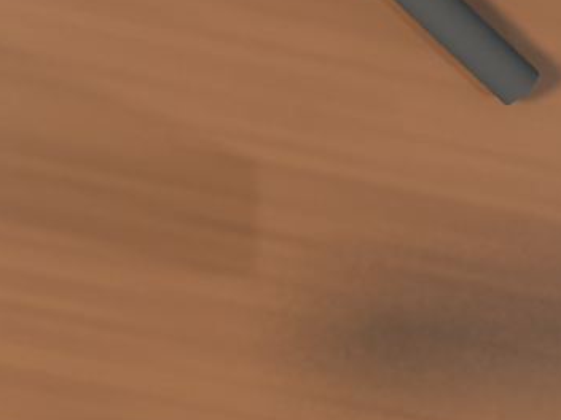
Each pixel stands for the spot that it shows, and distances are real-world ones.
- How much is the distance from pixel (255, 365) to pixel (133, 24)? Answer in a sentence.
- The straight-line distance between pixel (255, 365) and pixel (133, 24) is 0.058 m.
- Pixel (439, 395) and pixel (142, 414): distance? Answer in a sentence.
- A straight line from pixel (439, 395) to pixel (142, 414) would be 0.048 m long.
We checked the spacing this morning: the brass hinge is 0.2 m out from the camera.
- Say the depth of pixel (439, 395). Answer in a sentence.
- Along the camera's viewing axis, pixel (439, 395) is 0.17 m out.
